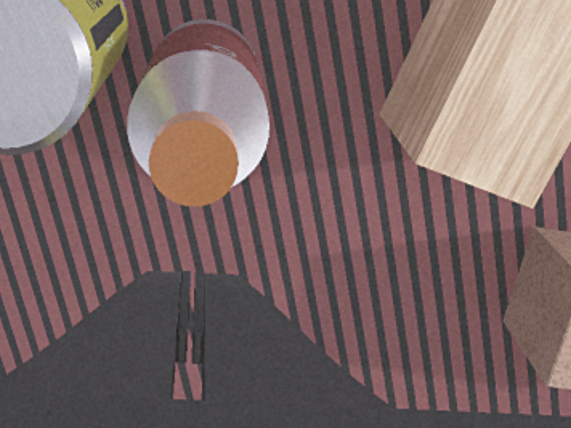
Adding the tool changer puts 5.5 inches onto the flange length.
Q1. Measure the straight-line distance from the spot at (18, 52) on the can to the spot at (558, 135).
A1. 8.6 inches

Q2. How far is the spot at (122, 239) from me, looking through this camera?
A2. 17.1 inches

